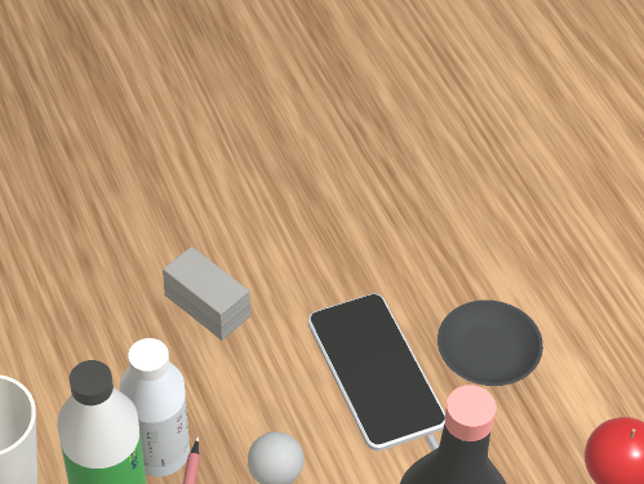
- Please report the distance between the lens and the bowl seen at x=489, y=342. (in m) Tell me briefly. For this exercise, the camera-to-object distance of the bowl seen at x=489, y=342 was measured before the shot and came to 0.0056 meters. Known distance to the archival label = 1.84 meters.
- 0.0056 meters can't be right. It looks like about 1.37 meters.
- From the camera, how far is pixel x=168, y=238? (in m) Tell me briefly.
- Estimated at 1.44 meters.
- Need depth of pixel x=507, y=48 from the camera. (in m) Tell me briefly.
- Around 1.6 meters.
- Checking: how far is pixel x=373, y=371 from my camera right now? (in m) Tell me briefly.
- It's 1.35 meters away.
